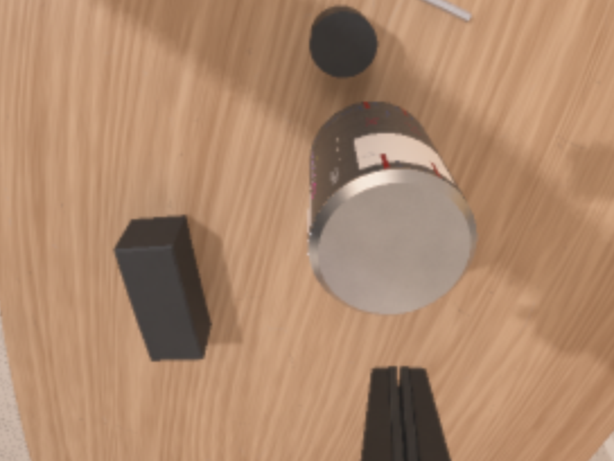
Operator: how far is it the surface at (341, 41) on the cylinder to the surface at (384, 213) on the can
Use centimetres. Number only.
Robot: 9.5
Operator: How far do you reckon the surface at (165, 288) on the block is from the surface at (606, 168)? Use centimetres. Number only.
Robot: 30
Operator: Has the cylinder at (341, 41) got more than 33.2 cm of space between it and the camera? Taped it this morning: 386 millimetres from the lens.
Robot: Yes.
